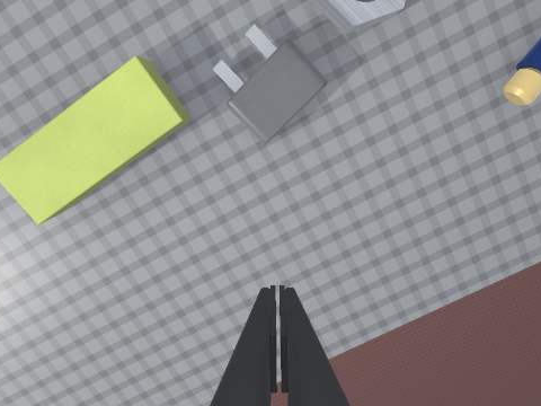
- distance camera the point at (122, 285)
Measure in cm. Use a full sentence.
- Relative to the camera, the point at (122, 285) sits at a depth of 20.9 centimetres.
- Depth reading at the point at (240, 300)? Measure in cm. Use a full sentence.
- The camera sees the point at (240, 300) at a depth of 21.2 centimetres.
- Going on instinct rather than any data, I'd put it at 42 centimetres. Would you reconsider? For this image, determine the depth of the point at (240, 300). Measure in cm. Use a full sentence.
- The point at (240, 300) is at a depth of 21.2 centimetres.
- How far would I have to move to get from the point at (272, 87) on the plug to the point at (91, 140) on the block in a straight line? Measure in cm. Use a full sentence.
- A straight line from the point at (272, 87) on the plug to the point at (91, 140) on the block would be 8.7 centimetres long.
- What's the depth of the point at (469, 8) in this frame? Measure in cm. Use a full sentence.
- The scene depth at the point at (469, 8) is 17.2 centimetres.
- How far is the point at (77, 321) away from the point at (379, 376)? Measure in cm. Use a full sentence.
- From the point at (77, 321) to the point at (379, 376) it is 134 centimetres.
